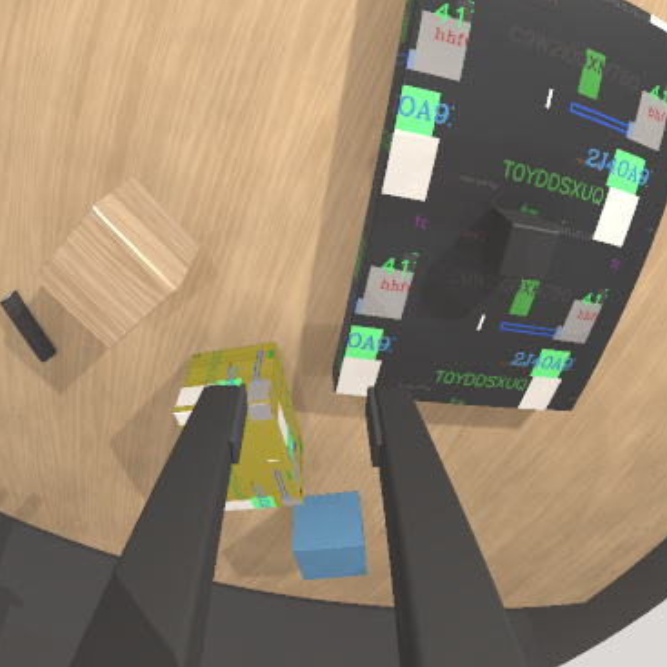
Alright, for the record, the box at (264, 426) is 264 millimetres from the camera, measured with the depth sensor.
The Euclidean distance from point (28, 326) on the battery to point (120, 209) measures 141 millimetres.
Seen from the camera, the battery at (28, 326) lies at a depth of 275 millimetres.
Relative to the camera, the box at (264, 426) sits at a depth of 264 millimetres.
